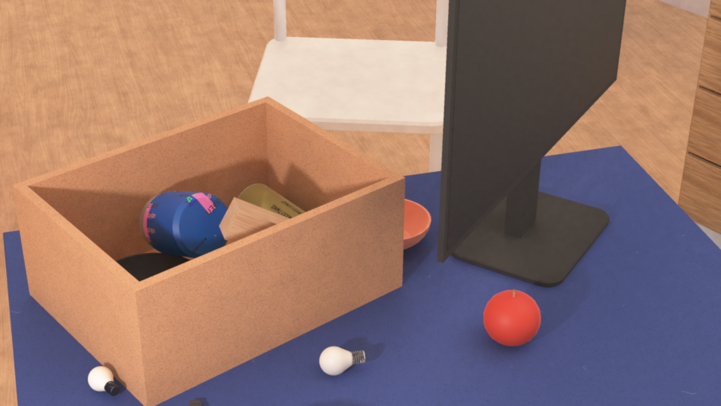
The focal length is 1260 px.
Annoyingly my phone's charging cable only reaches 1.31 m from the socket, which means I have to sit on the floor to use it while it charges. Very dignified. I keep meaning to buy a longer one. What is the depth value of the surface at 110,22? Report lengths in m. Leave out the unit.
4.22
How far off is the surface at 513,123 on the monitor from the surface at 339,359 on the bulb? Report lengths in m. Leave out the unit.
0.38
